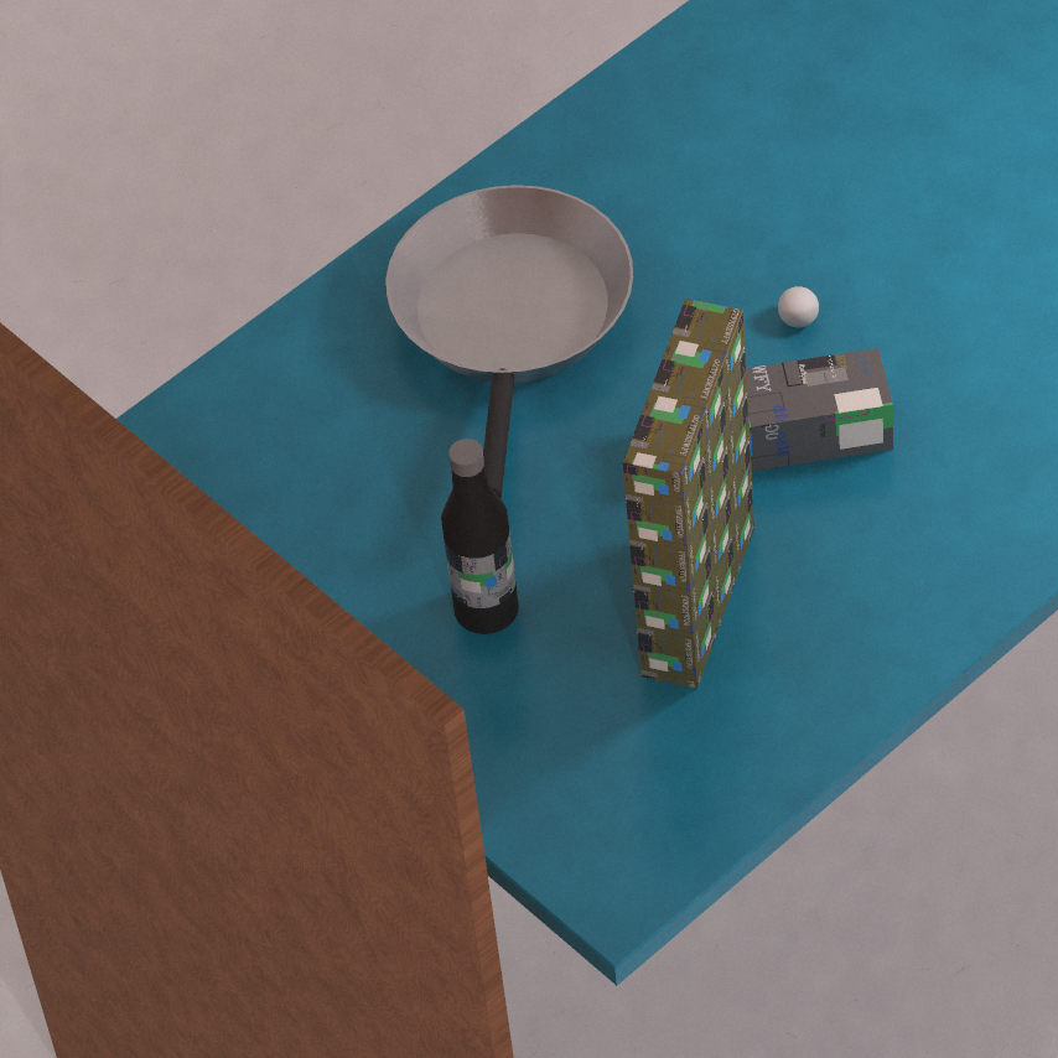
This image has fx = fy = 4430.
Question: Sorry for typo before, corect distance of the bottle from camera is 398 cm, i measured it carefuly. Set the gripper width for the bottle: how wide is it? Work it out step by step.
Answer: Distance ≈ 398.0 cm (your figure)
Edge pixels: (443, 540), (510, 532)
Size in the image = √((510 − 443)² + (540 − 532)²) = 67 px
Real size = distance × size in the image ÷ focal length = 398.0 × 67 ÷ 4430 = 6.0 cm
